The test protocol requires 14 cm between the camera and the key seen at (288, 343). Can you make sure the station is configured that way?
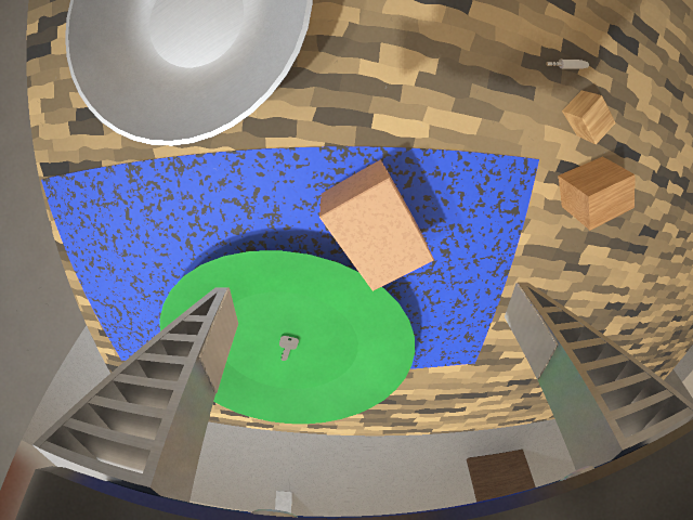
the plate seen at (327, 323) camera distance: 31.5 cm
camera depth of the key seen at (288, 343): 32.4 cm
